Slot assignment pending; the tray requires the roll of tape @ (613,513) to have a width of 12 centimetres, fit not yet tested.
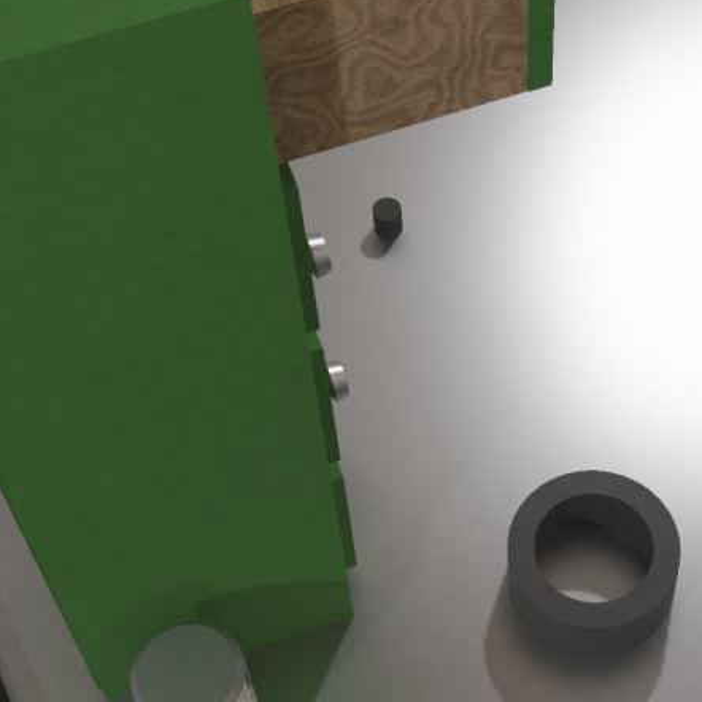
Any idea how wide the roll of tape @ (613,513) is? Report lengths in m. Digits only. 0.11
